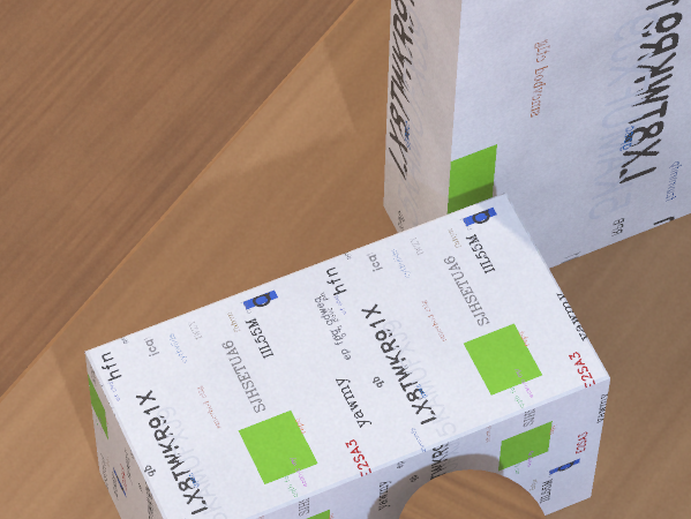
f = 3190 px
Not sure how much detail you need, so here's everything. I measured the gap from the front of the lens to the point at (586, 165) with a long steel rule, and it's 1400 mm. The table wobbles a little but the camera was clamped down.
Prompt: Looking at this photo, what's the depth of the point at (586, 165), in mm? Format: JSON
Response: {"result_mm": 1400}

